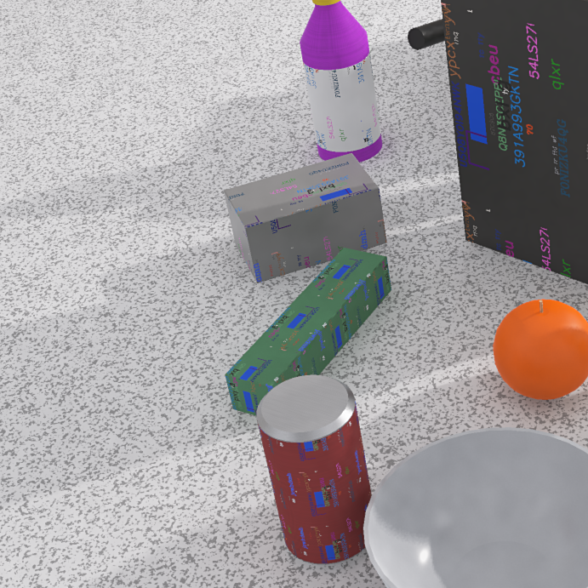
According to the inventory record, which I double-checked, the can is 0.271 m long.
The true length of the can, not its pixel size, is 0.271 m.
